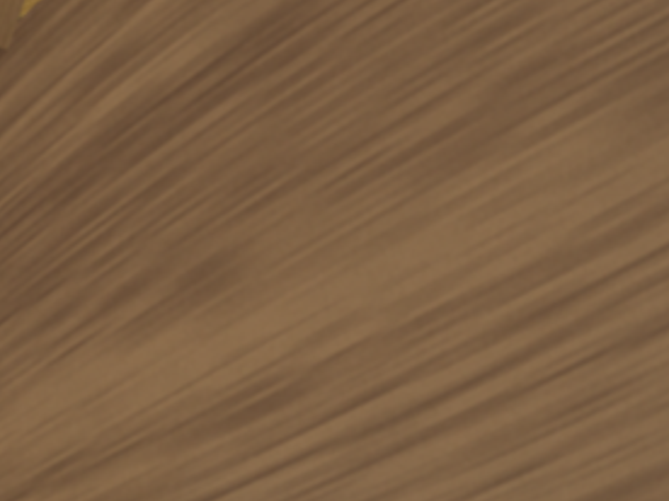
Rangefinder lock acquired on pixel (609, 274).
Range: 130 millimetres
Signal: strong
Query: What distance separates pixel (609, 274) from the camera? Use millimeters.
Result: 130 millimetres.
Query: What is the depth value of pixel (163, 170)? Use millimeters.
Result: 158 millimetres.
